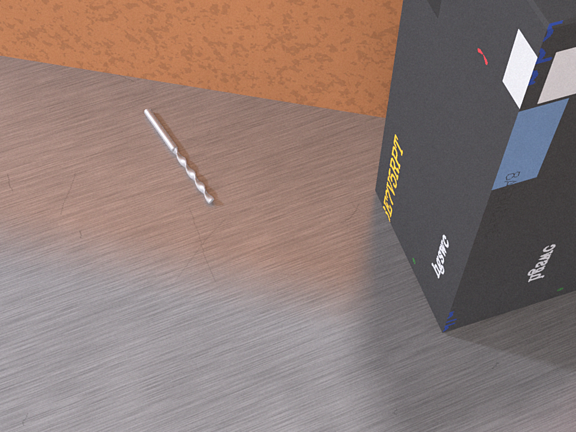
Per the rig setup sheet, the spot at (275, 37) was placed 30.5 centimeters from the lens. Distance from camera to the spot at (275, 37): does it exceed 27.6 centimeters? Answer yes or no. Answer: Yes.
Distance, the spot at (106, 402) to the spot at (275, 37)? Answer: Approx. 13.4 centimeters.
